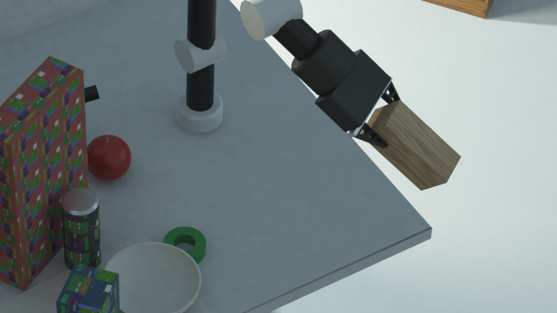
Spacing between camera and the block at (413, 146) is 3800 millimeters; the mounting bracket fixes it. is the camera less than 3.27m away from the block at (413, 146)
no
